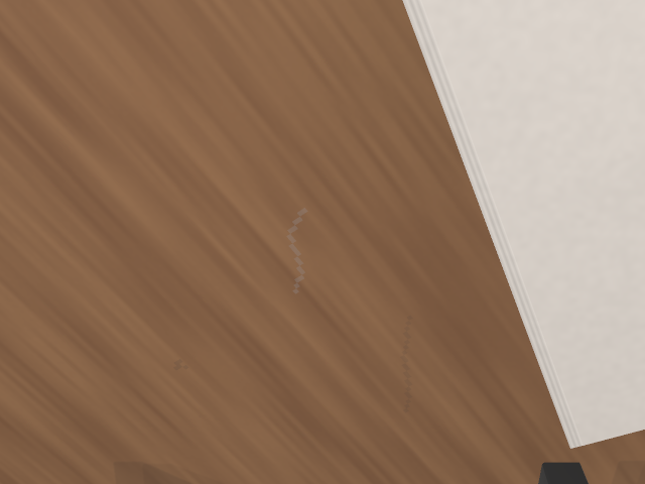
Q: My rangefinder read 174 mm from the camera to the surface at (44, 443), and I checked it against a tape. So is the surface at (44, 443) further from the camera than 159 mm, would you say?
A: yes
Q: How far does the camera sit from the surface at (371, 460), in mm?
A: about 170 mm
